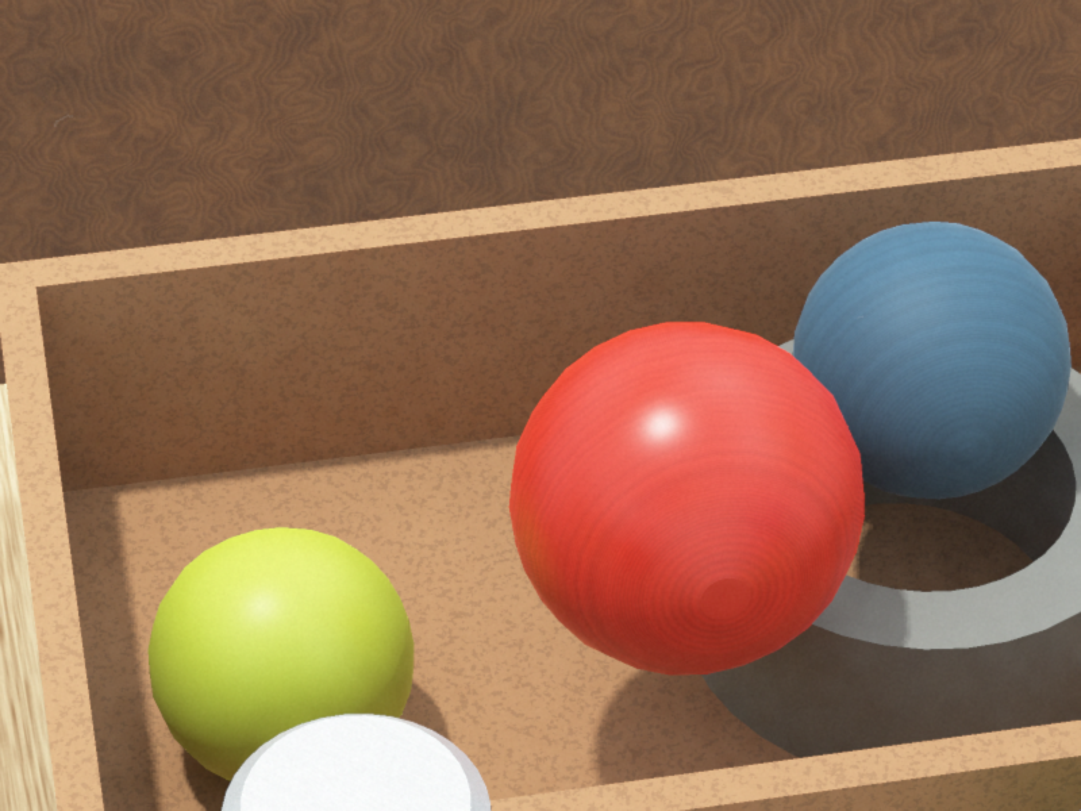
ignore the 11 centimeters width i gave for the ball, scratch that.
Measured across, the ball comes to 6 centimeters.
